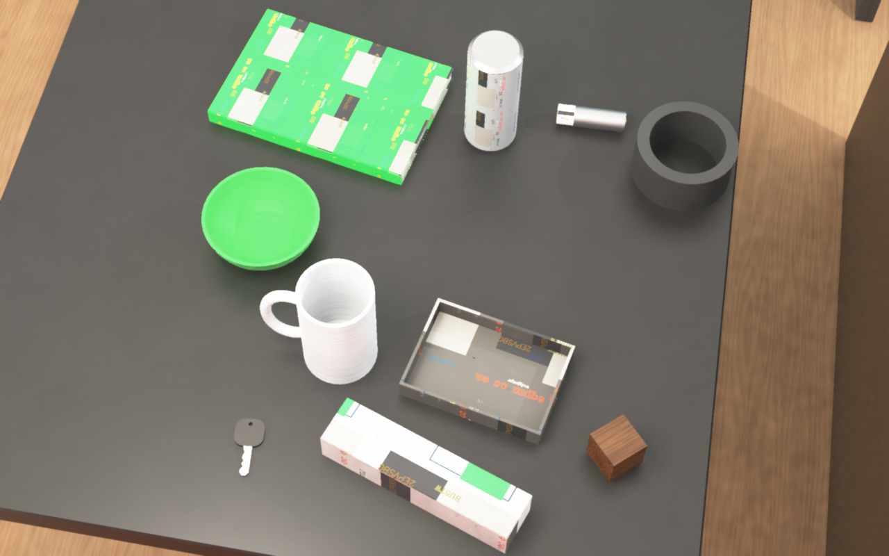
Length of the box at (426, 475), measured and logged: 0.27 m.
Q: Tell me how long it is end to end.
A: 0.27 m
